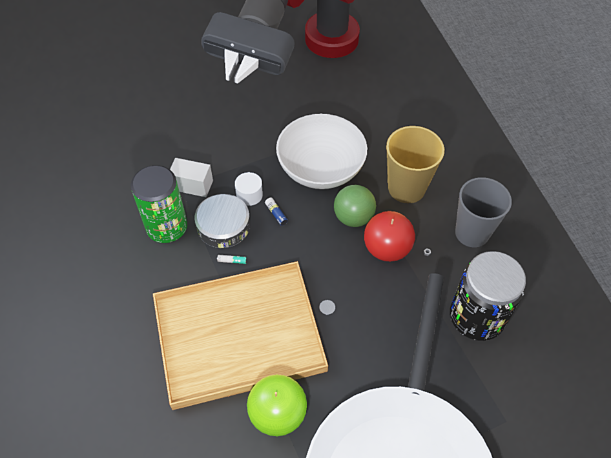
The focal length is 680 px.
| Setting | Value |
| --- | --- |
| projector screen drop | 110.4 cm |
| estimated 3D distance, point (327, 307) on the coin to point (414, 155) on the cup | 29.8 cm |
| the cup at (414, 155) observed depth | 112.3 cm |
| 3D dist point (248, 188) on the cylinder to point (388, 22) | 51 cm |
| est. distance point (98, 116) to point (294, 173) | 38 cm |
